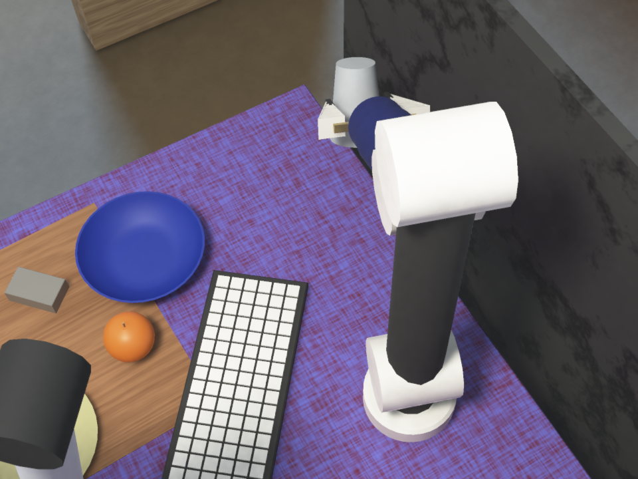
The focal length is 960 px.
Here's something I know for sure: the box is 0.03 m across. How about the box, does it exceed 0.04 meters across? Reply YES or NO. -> NO
